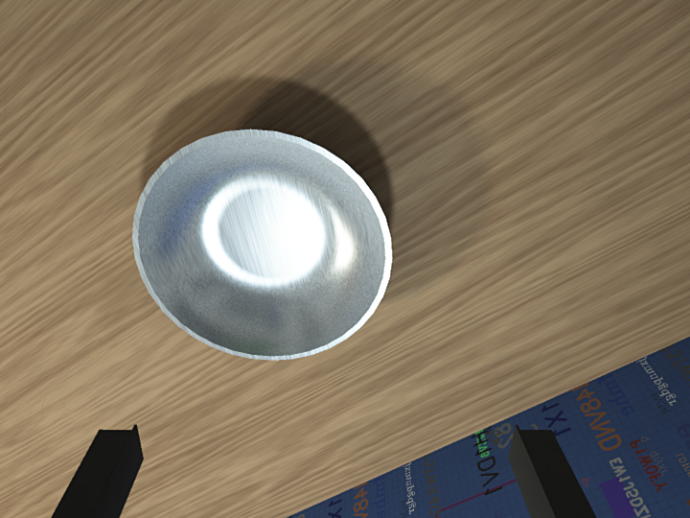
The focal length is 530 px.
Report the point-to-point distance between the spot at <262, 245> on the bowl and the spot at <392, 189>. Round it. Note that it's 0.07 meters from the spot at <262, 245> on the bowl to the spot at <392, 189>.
Using the given value, 0.07 meters.
